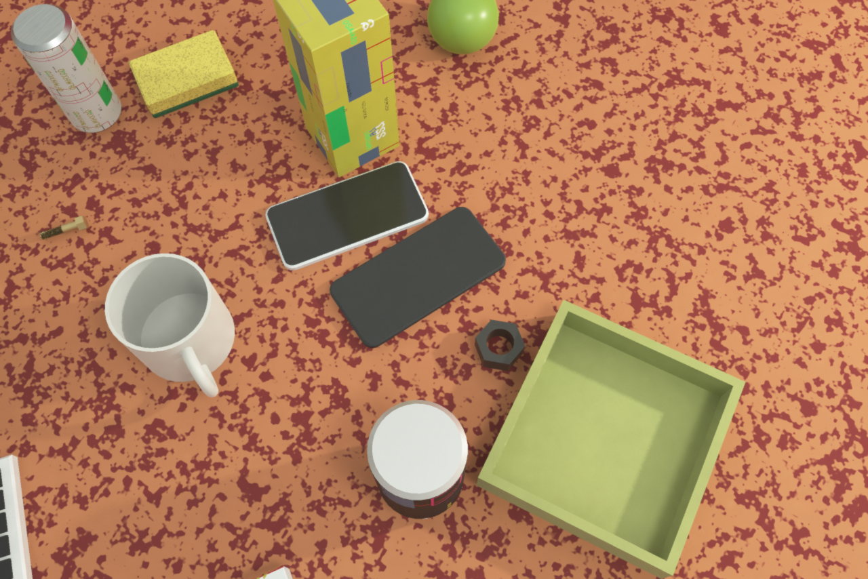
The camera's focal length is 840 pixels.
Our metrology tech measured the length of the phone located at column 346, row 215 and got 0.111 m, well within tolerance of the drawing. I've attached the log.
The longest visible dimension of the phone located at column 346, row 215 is 0.111 m.
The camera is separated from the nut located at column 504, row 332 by 0.573 m.
